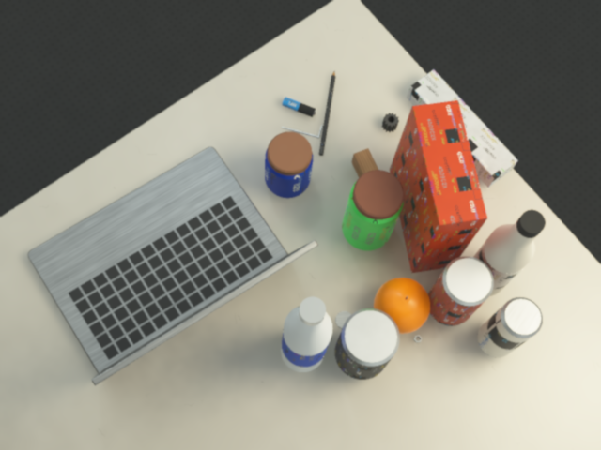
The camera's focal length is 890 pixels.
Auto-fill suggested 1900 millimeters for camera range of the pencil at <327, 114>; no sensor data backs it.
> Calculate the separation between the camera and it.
Around 1329 millimeters.
